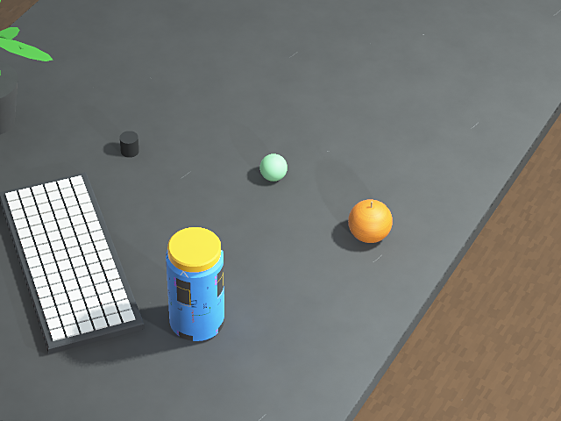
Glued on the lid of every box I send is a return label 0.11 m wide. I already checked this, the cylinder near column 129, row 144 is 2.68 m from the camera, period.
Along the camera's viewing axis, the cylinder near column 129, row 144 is 2.68 m out.
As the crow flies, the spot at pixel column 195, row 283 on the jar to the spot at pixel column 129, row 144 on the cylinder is 0.46 m.
